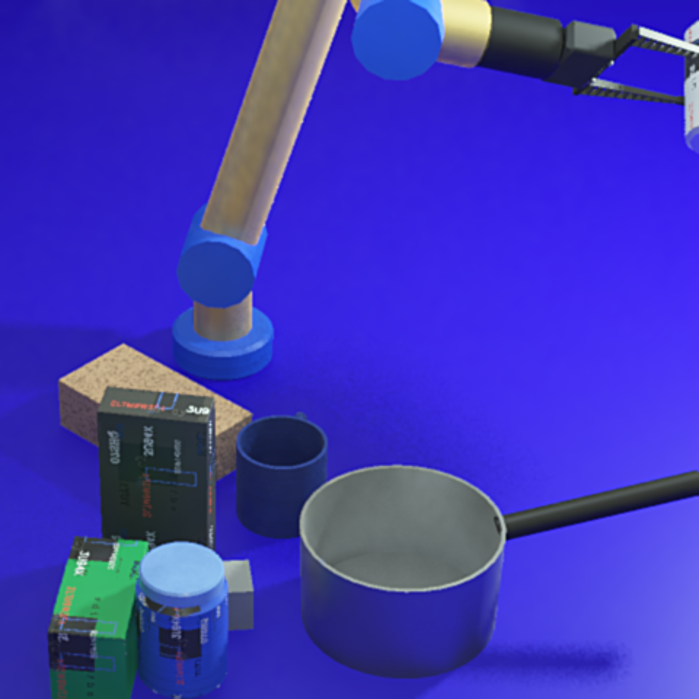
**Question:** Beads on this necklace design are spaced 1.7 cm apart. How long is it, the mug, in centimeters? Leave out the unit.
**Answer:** 11

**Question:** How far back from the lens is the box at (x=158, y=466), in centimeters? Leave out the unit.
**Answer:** 192

